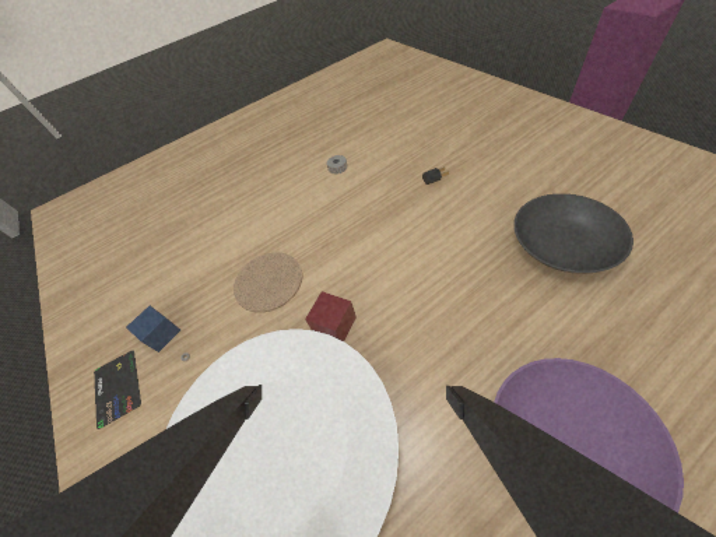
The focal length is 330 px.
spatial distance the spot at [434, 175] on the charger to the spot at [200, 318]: 42 cm
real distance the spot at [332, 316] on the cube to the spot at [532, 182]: 38.8 cm
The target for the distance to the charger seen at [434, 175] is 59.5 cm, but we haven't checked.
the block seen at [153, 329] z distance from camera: 42.3 cm
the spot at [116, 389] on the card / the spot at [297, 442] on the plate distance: 25.4 cm
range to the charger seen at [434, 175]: 54.5 cm
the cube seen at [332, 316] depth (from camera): 39.1 cm
